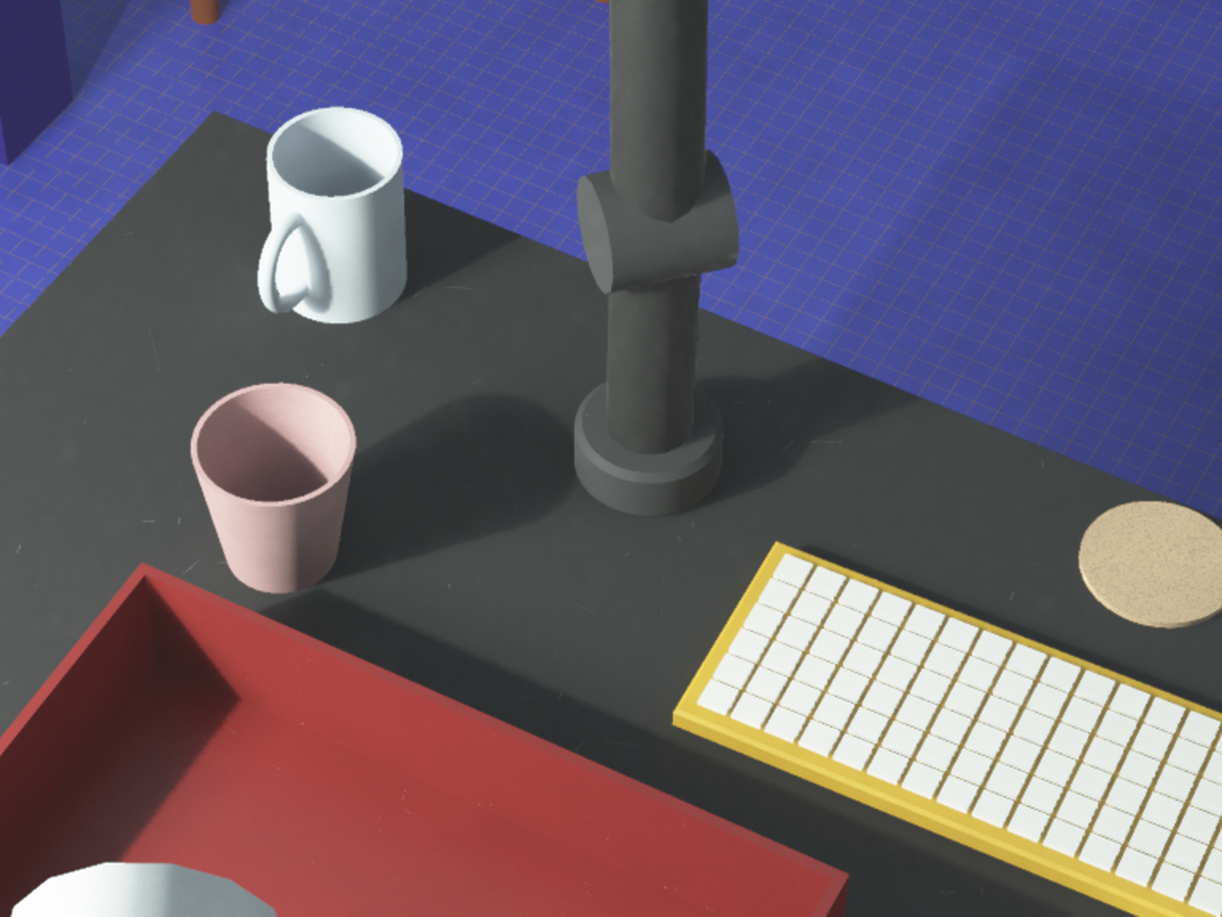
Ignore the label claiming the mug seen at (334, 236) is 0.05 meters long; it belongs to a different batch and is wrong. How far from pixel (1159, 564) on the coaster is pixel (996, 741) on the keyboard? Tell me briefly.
Around 0.16 meters, point to point.

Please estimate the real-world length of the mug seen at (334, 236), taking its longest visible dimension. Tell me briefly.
0.12 meters.

